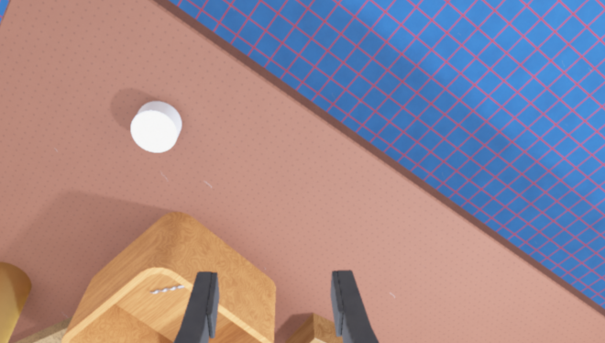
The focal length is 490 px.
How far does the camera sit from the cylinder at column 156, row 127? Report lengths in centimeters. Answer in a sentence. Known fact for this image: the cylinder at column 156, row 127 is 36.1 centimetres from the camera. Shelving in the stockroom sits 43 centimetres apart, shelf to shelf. The camera sees the cylinder at column 156, row 127 at a depth of 36.1 centimetres.
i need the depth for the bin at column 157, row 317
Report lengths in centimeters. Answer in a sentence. Relative to the camera, the bin at column 157, row 317 sits at a depth of 48.7 centimetres.
